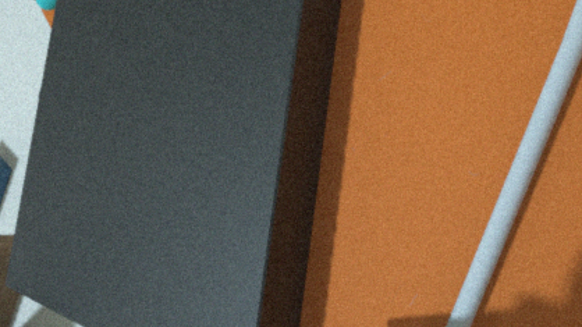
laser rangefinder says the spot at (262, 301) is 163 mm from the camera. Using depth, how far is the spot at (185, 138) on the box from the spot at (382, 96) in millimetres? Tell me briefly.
Straight line: 86 mm.
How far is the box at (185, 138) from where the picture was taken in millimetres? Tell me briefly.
The camera is 202 mm from the box at (185, 138).
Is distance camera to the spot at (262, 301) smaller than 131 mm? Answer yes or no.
No
